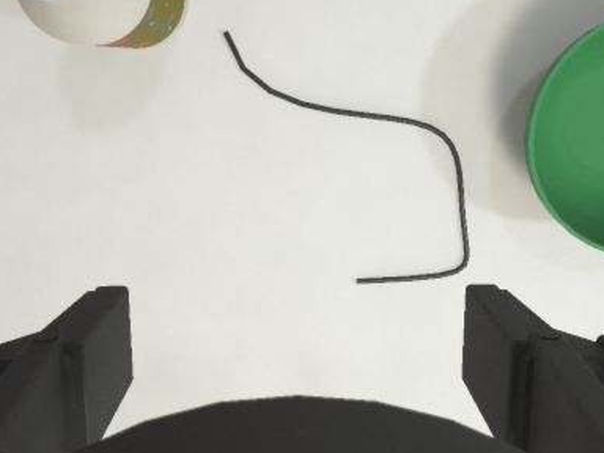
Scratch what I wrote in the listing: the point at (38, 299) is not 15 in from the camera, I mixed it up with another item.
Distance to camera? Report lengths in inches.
18.9

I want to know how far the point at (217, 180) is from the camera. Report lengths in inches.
17.9

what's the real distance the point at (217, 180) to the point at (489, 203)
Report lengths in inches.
7.8

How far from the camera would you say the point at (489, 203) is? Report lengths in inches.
18

